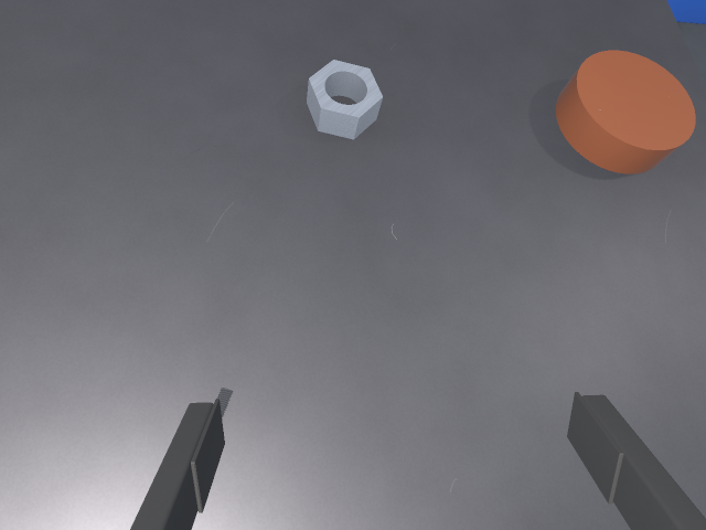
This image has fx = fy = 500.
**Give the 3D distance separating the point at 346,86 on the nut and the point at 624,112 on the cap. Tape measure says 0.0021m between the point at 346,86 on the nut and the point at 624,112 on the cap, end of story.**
0.0021m can't be right. It looks like about 0.116m.

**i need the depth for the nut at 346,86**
0.203m

